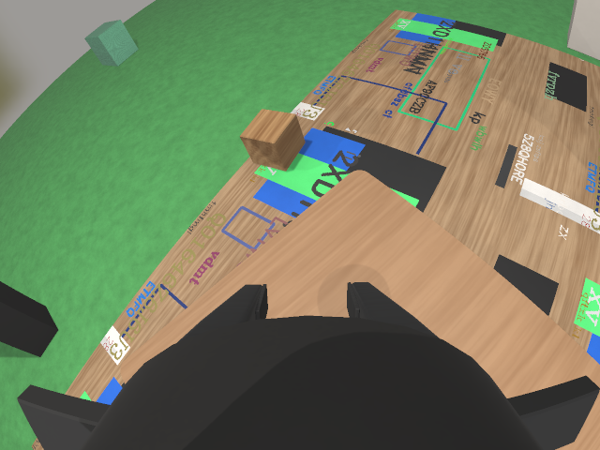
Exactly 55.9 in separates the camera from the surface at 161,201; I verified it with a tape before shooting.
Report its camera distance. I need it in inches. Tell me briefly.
55.9 in.

